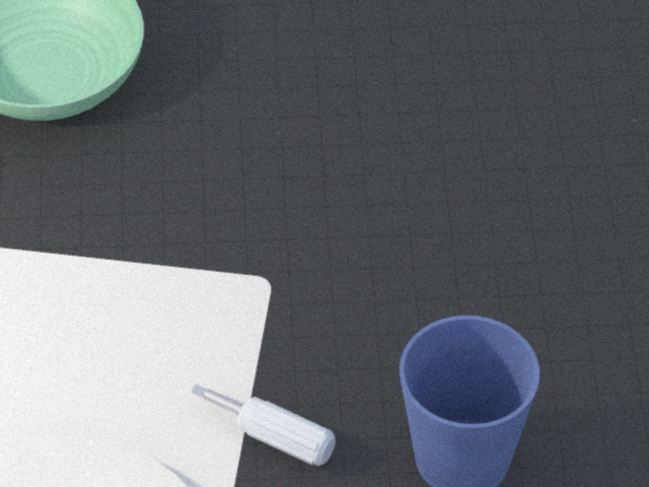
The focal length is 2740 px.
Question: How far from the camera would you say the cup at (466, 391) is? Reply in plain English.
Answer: 1.85 m from the camera.

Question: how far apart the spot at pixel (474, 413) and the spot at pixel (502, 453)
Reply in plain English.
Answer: They're about 0.07 m apart.

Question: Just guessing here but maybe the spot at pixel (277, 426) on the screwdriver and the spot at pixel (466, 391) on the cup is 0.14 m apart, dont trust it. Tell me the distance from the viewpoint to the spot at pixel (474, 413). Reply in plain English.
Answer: It's 1.86 m away.

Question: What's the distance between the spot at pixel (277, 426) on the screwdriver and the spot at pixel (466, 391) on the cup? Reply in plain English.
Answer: Close to 0.13 m.

